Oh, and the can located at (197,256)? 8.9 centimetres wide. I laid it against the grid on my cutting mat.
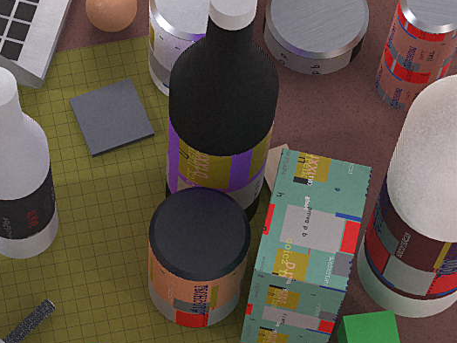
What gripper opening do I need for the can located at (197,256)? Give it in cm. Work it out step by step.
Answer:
Real size ≈ 8.9 cm (as stated)
So the width is 8.9 cm.
